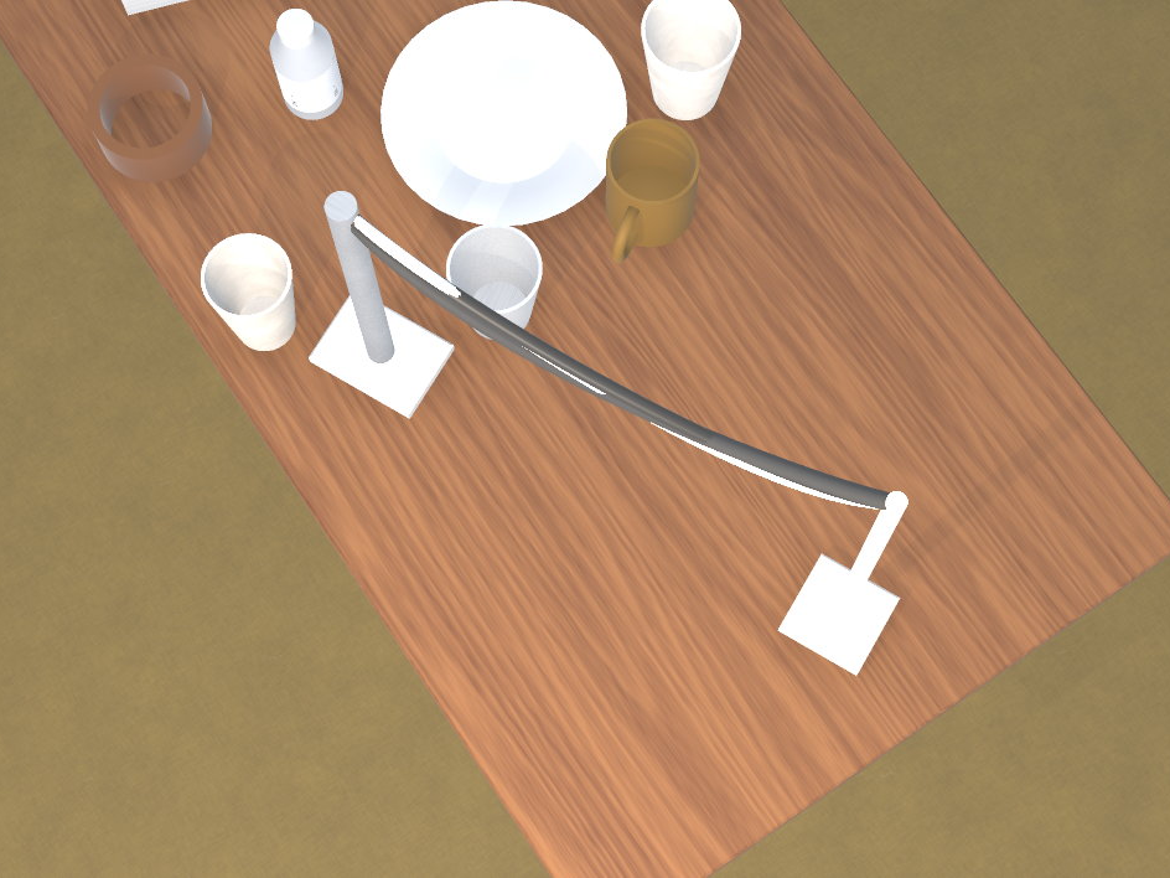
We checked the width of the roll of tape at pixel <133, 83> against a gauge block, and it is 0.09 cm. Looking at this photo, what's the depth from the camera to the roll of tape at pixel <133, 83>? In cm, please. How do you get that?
0.09 cm can't be right, so I'll go by the picture.
Real size ~ 9.4 cm
Edges: (99, 143), (201, 92)
Size in pixels = sqrt((201 - 99)**2 + (143 - 92)**2) = 114 px
Focal length ~ 2230 px
Depth = focal length * real size / size in pixels = 2230 * 9.4 / 114 = 183.9 cm
